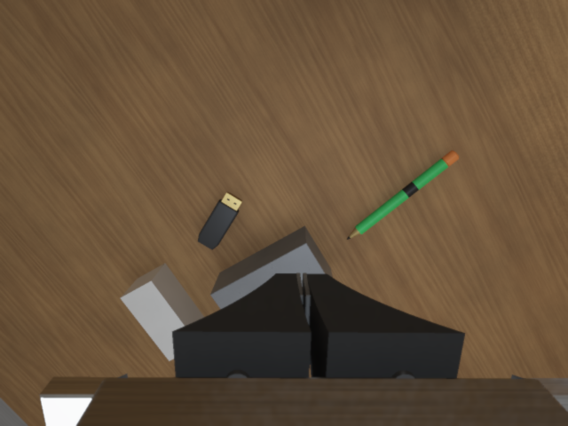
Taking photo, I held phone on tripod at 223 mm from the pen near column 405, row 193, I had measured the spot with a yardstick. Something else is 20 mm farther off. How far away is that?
It works out to 243 mm.
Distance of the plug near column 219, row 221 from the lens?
231 mm.
